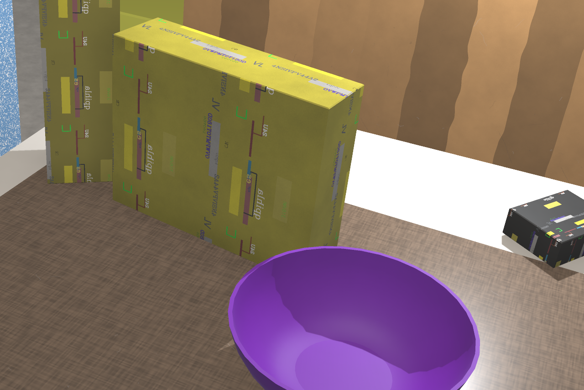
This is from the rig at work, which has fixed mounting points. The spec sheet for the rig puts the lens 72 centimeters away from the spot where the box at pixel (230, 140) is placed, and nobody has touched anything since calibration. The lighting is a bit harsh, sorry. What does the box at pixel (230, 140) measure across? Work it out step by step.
Depth = 72.0 cm (given)
Opposite edges: (113, 109), (346, 185)
Span in pixels = √((346 − 113)² + (185 − 109)²) = 245 px
Focal length ≈ 820 px
Real span = depth × span in pixels ÷ focal length = 72.0 × 245 ÷ 820 = 21.5 cm
